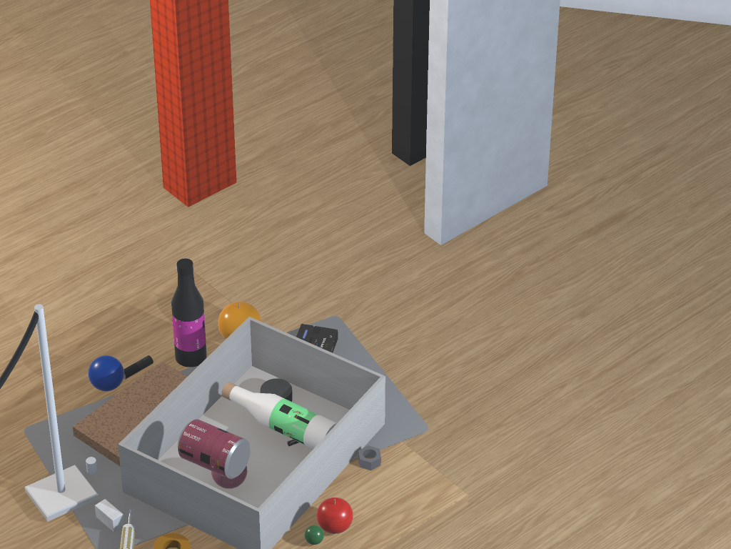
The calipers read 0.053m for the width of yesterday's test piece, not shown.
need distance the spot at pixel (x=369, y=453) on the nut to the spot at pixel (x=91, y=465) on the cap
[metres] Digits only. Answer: 0.5
